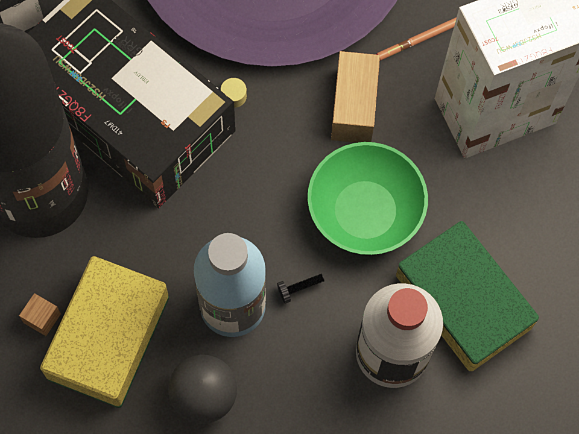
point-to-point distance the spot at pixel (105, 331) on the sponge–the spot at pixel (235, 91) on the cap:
255 mm
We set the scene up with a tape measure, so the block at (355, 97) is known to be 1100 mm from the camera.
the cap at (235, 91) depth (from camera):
1125 mm
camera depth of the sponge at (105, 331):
1030 mm
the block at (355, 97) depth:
1100 mm
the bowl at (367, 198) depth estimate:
1105 mm
